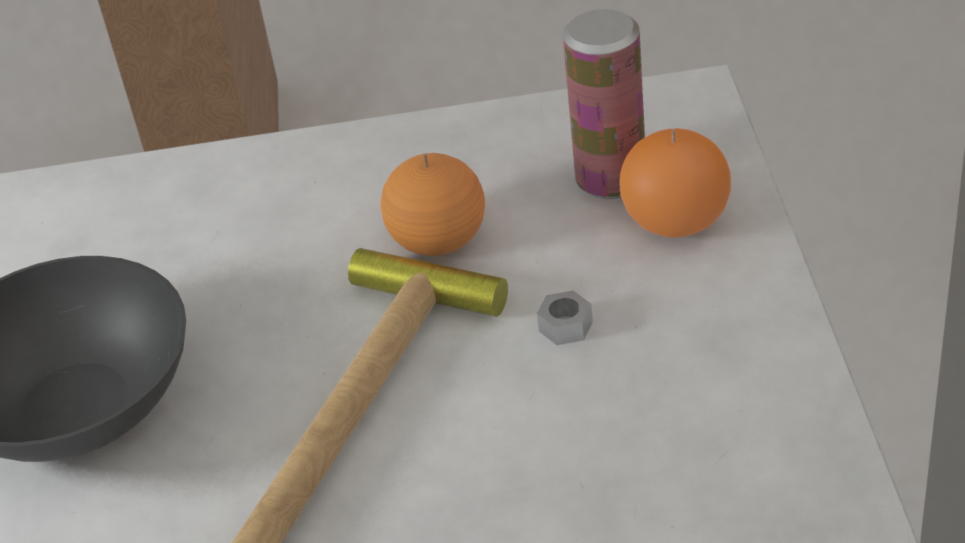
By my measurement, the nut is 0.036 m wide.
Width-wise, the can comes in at 0.052 m.
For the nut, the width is 0.036 m.
